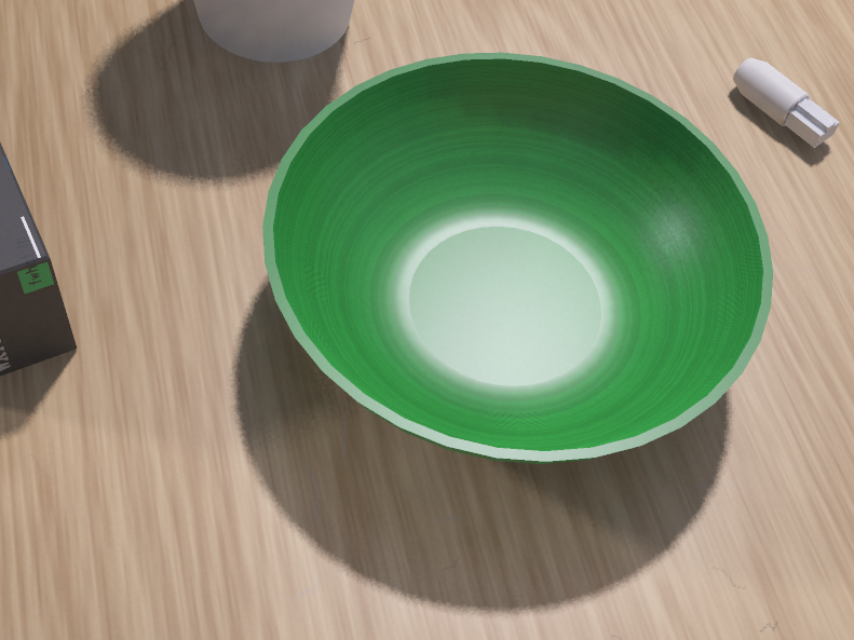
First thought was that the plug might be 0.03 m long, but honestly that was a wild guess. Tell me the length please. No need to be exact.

0.04 m.

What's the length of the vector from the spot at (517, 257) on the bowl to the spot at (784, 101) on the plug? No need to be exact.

0.12 m.

